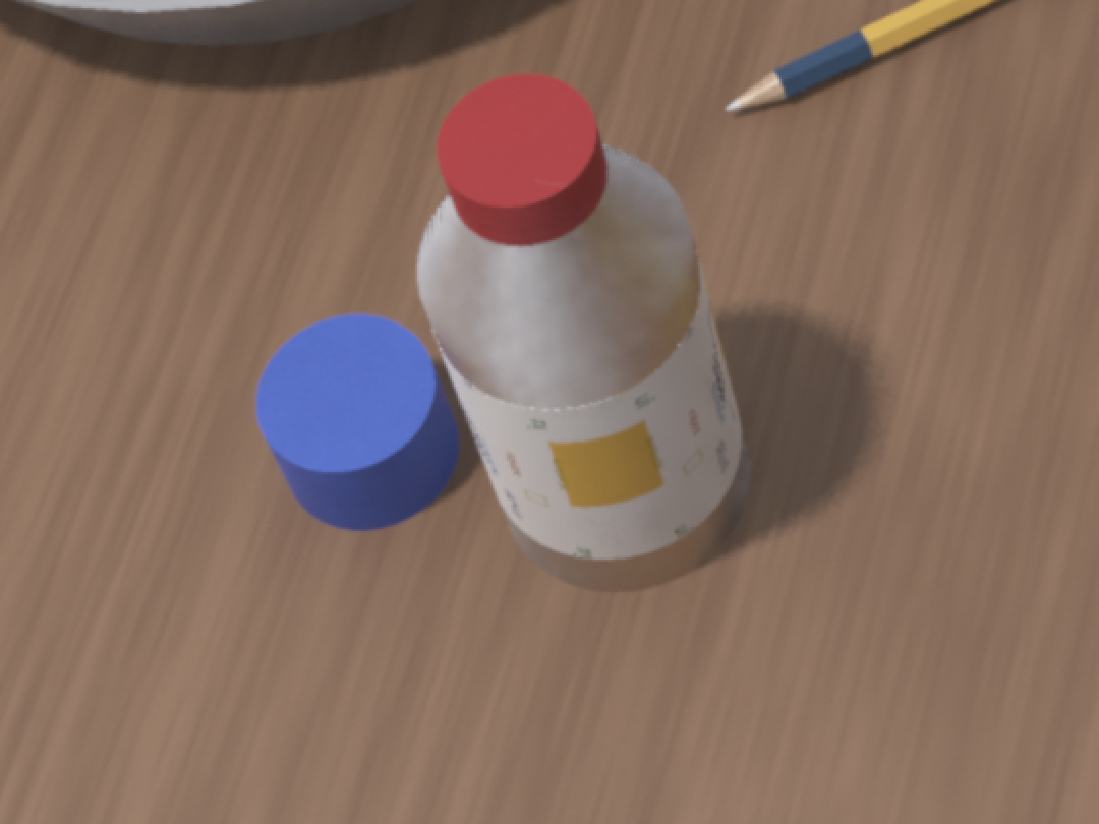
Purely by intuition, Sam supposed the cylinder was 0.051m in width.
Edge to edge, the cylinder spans 0.038m.
